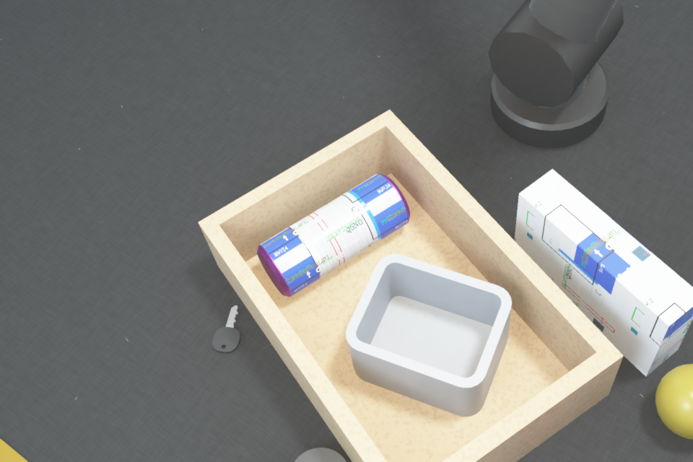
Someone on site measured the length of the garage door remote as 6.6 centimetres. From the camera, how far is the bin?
74.2 centimetres.
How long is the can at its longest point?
13.7 centimetres.
